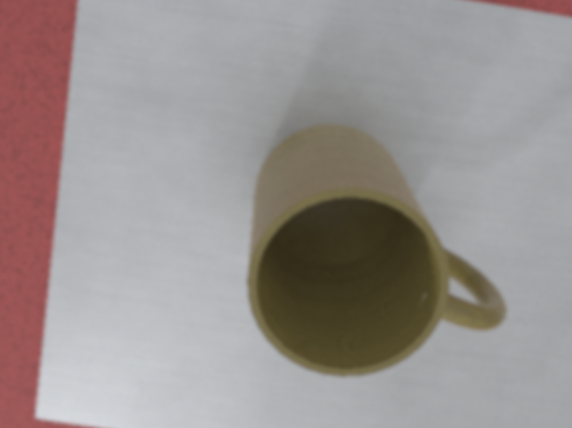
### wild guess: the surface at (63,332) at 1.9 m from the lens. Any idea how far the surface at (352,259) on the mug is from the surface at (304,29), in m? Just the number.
0.106

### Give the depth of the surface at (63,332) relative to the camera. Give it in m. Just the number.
0.409

